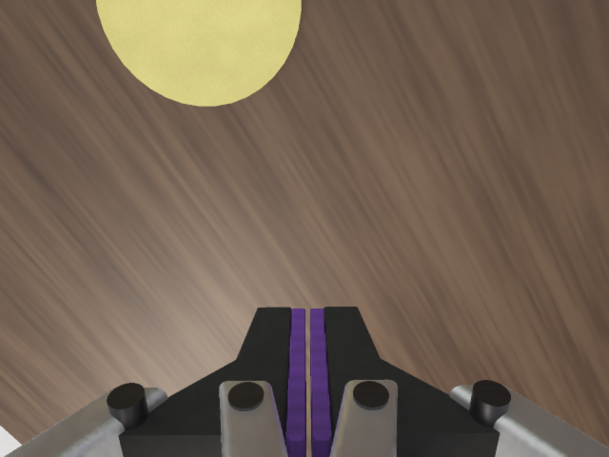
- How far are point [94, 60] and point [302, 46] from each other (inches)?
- About 3.7 inches
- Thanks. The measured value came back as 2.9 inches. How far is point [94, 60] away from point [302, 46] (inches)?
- 2.9 inches
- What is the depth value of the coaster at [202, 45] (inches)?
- About 6.3 inches
